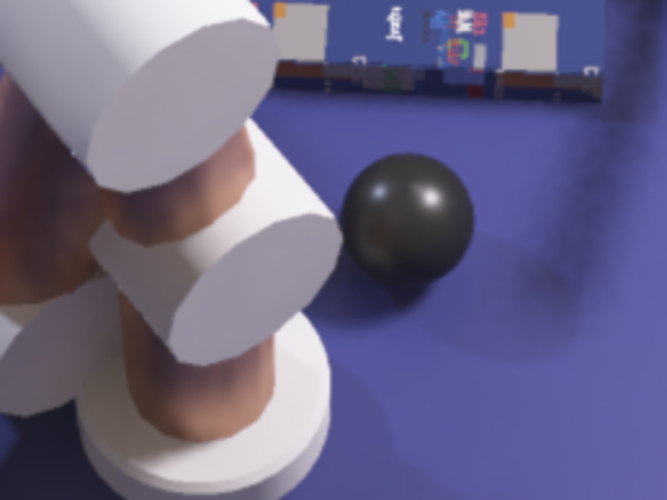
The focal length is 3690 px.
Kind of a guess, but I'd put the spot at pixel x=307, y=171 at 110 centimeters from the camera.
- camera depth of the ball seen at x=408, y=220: 179 centimeters
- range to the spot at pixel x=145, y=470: 174 centimeters
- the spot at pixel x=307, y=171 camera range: 188 centimeters
